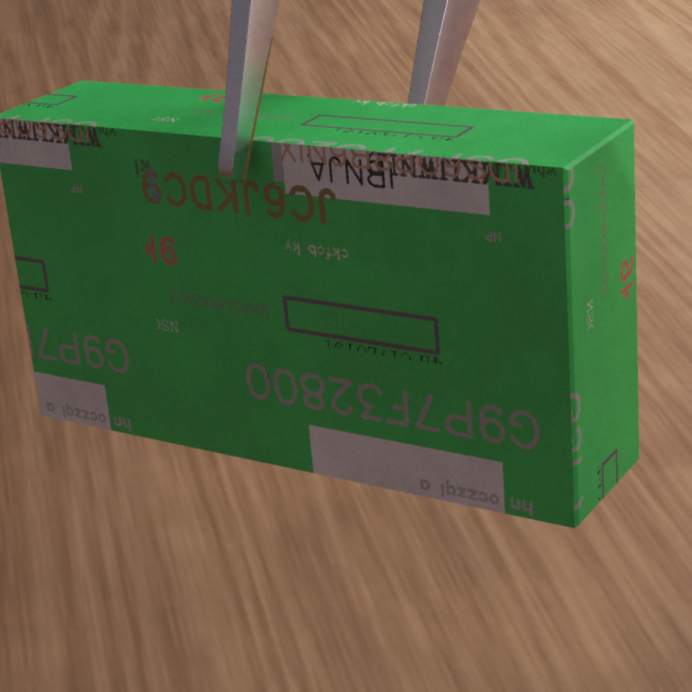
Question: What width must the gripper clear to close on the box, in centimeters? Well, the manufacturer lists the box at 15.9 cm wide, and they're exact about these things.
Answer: The answer is 15.9 cm.

